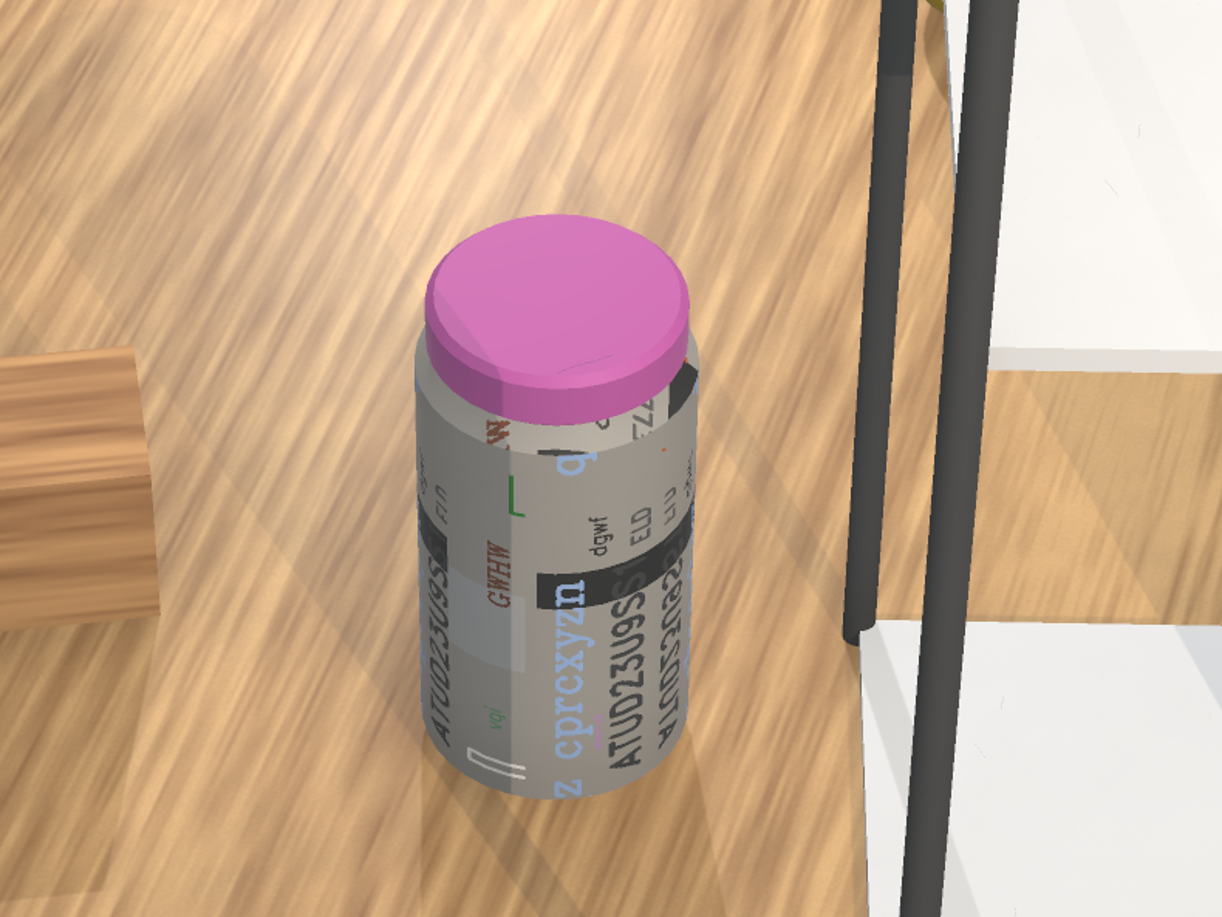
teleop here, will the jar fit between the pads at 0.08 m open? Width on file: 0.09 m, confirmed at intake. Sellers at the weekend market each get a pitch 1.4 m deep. nope
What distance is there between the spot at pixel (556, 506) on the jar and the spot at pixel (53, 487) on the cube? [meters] 0.21 m
